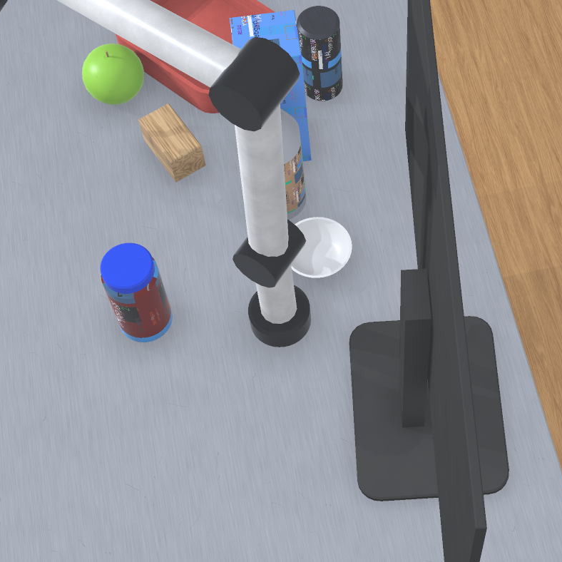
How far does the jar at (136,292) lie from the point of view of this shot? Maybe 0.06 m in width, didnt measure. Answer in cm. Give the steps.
Actual span ~ 6.1 cm
Endpoints: (110, 301), (162, 283)
Span in the image = sqrt((162 - 110)**2 + (301 - 283)**2) = 55 px
Focal length ~ 1290 px
Depth = focal length * actual span / span in the image = 1290 * 6.1 / 55 = 143.1 cm
